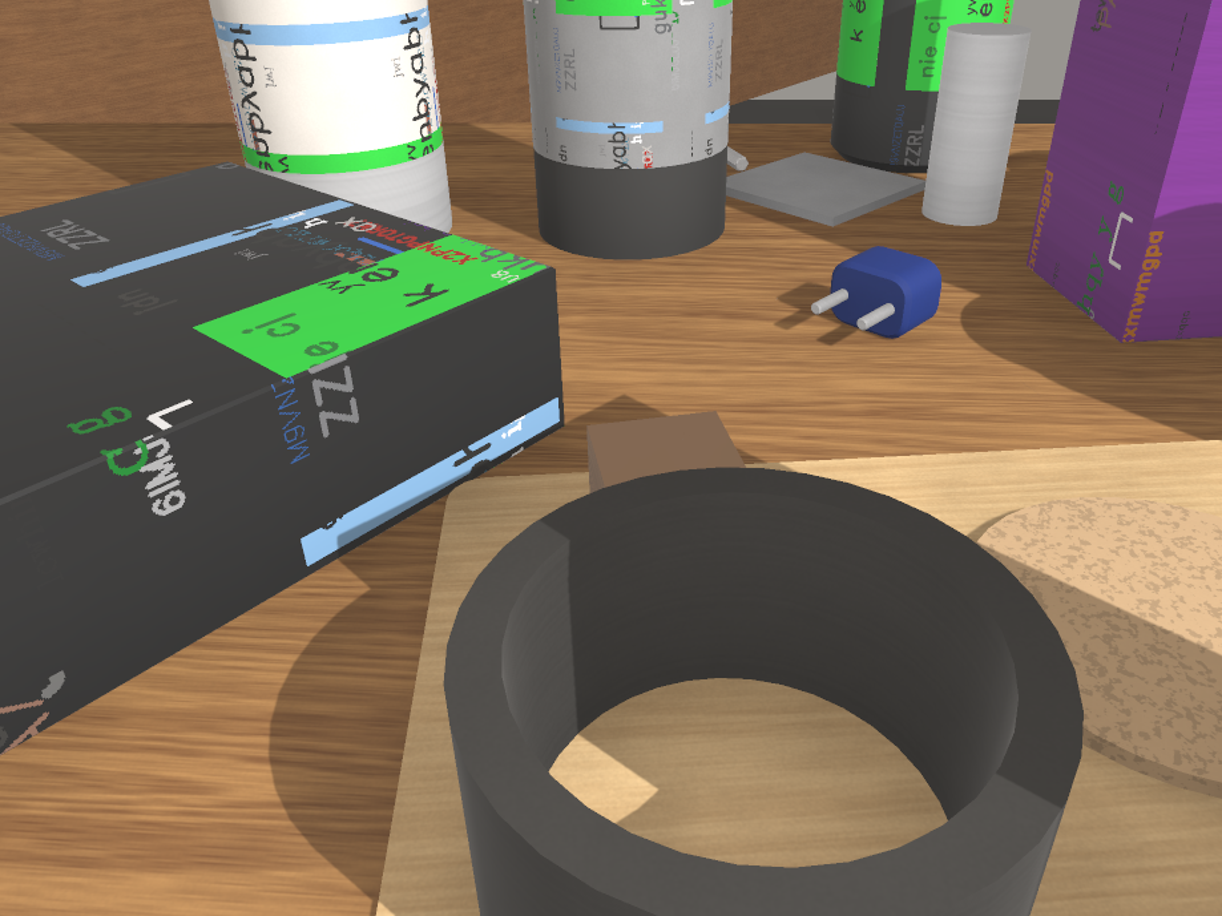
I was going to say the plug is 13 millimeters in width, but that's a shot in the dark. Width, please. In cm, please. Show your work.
Distance ≈ 34.4 cm
Endpoints: (833, 273), (936, 308)
Size in the image = √((936 − 833)² + (308 − 273)²) = 109 px
Focal length ≈ 950 px
Real size = distance × size in the image ÷ focal length = 34.4 × 109 ÷ 950 = 3.9 cm
